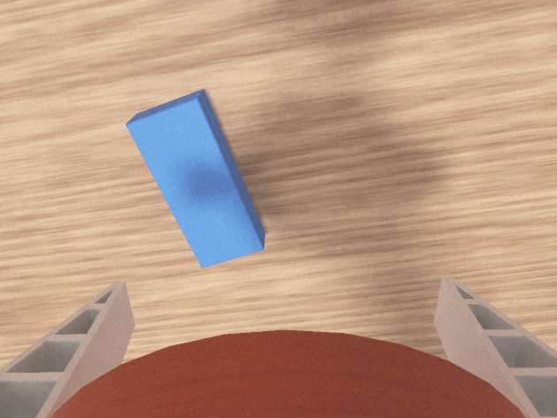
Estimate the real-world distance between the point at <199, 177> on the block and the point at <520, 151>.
approximately 6.6 inches

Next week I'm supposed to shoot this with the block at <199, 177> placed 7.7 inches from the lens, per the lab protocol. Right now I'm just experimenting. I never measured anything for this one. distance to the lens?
approximately 8.4 inches

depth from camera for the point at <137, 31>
approximately 7.9 inches

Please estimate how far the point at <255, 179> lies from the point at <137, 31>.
approximately 3.6 inches

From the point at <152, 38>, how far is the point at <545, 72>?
approximately 7.4 inches

